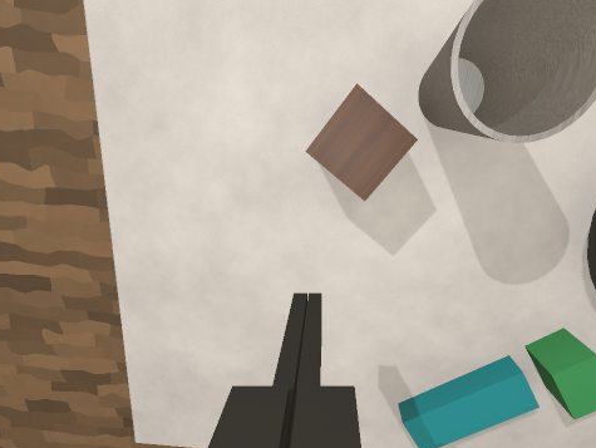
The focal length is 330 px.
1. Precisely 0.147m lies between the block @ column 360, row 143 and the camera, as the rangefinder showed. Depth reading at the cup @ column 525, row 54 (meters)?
0.131m
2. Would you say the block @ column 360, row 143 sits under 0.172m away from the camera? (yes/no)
yes
